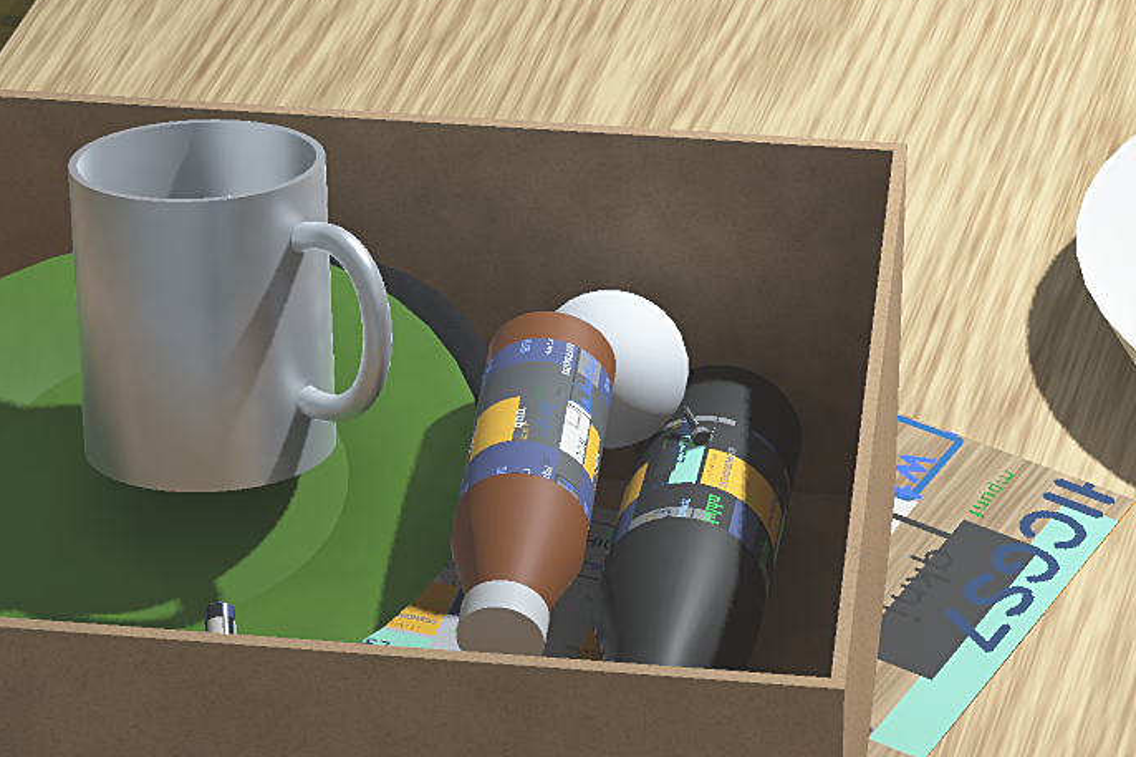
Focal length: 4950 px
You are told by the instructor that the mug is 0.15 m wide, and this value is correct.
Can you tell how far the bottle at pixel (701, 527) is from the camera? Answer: It's 2.33 m away.
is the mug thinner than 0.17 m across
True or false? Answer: True.
